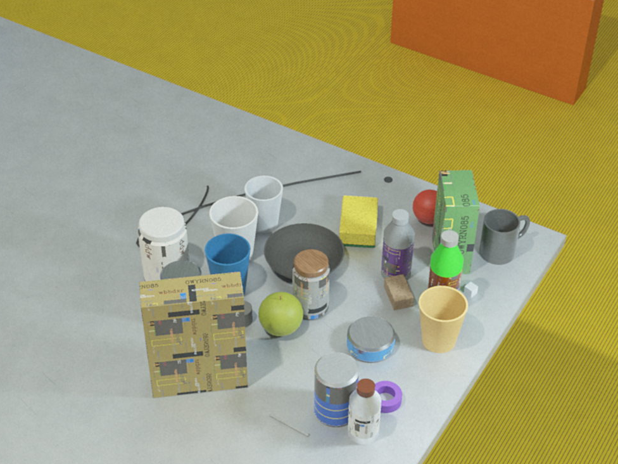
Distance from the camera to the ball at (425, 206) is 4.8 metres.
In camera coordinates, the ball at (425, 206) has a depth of 4.8 metres.
